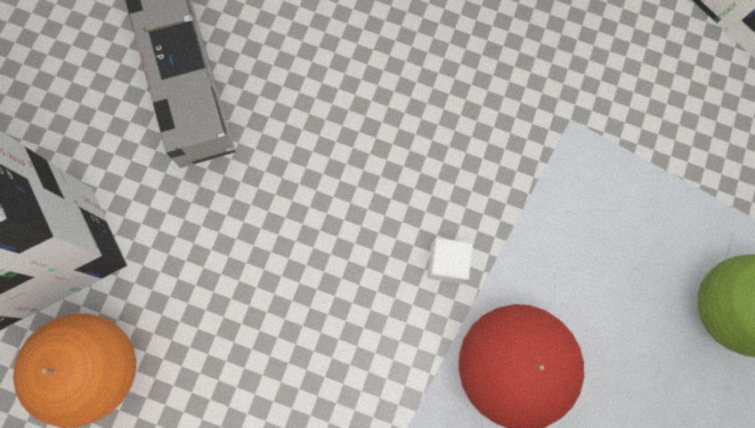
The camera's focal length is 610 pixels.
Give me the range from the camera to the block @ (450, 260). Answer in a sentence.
The depth of the block @ (450, 260) is 16.2 inches.
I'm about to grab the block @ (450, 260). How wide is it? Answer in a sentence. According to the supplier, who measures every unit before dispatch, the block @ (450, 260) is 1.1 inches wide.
Measured across, the block @ (450, 260) comes to 1.1 inches.
